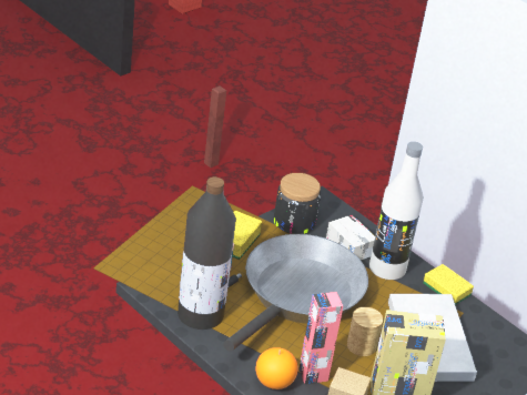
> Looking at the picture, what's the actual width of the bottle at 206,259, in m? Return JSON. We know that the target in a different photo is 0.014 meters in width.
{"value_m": 0.09}
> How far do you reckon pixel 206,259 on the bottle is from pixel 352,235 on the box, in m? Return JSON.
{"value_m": 0.42}
